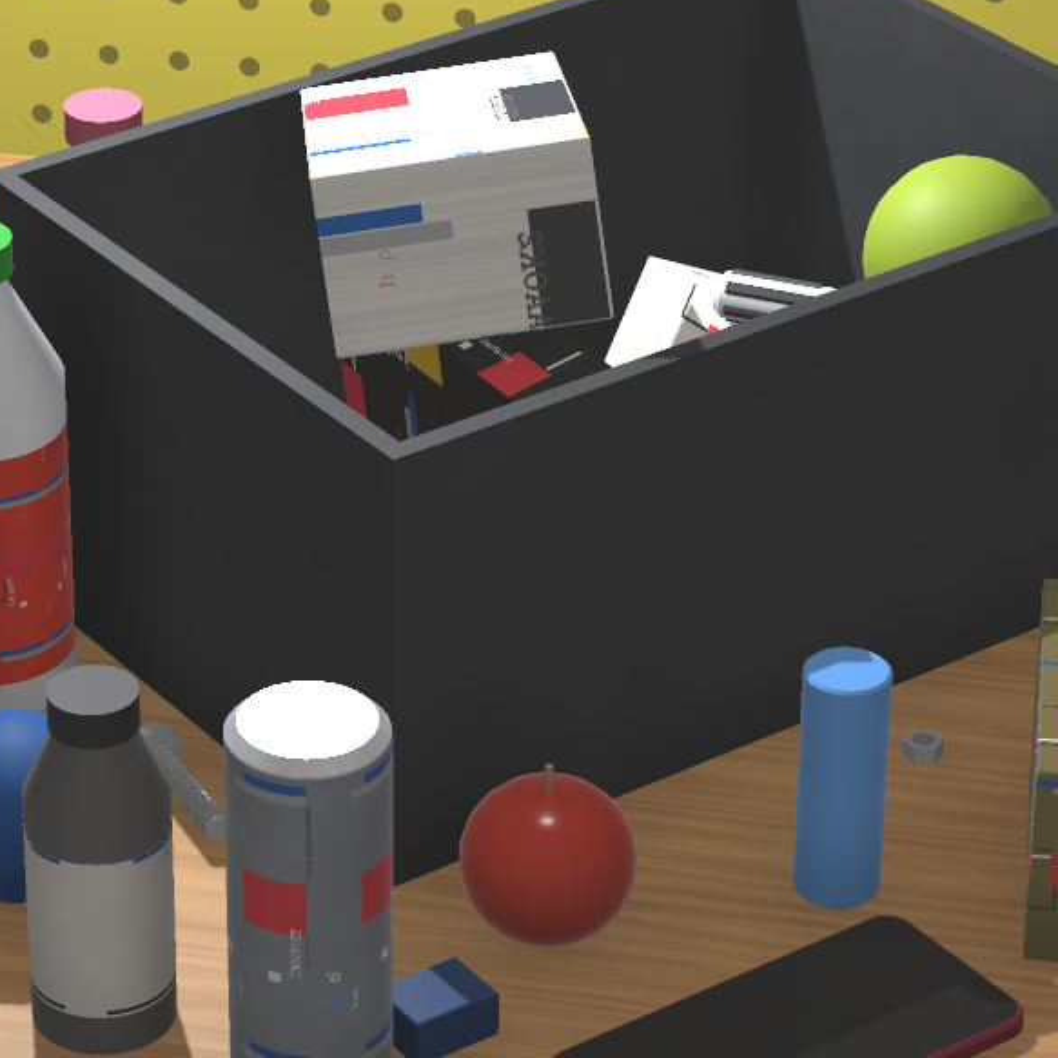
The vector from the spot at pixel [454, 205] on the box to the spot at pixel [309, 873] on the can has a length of 0.3 m.
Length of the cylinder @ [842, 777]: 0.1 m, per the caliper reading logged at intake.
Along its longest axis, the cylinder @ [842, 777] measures 0.1 m.
